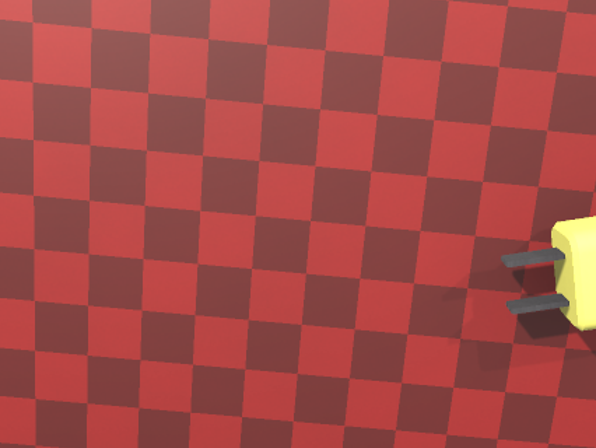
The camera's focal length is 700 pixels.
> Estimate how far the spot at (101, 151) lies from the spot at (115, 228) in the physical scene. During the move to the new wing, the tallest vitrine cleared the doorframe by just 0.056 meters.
roughly 0.021 meters
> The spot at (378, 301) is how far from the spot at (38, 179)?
roughly 0.097 meters
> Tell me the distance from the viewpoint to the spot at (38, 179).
roughly 0.19 meters
